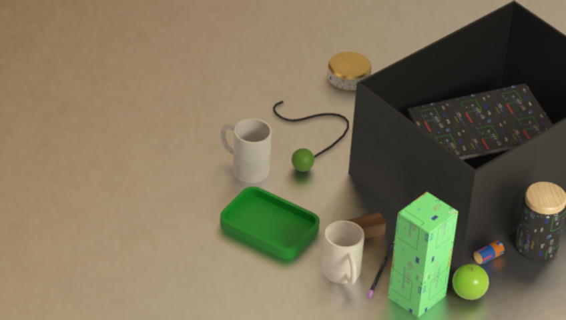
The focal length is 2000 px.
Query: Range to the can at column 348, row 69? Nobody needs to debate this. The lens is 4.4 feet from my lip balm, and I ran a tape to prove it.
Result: roughly 12.7 feet
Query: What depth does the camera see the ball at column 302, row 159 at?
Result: roughly 12 feet
